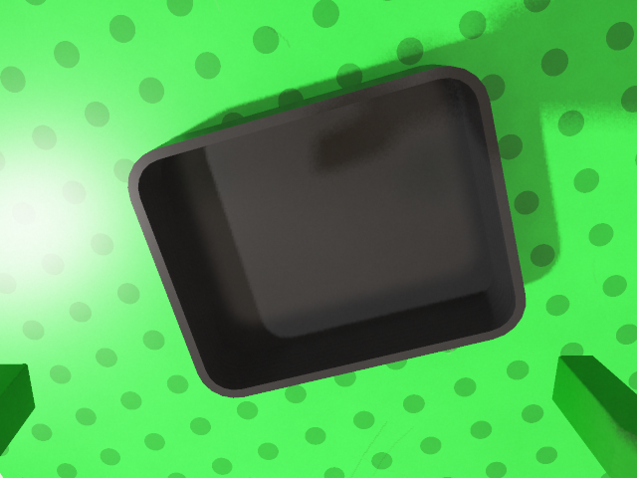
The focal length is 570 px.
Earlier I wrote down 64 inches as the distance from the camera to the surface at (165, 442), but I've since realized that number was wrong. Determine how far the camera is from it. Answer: Depth: 9.1 inches.
